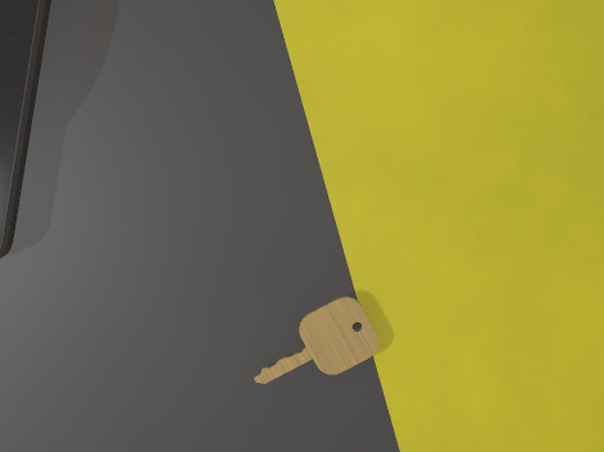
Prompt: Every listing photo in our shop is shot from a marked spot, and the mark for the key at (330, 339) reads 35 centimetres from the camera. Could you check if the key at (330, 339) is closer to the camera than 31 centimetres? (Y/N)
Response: N

